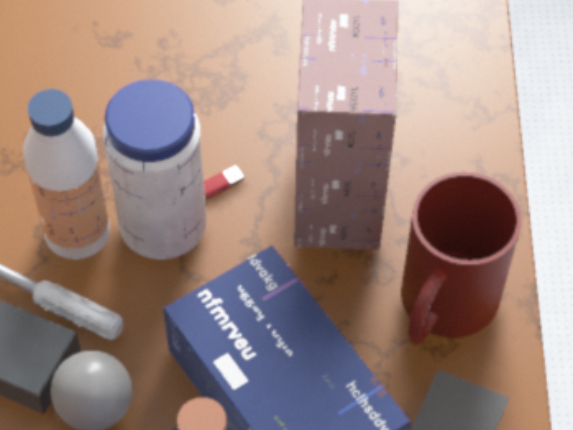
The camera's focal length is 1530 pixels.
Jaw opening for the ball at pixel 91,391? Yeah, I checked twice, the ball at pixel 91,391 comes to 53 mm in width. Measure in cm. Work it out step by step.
True span ≈ 5.3 cm (your figure)
No estimate is needed, so the answer is 5.3 cm.
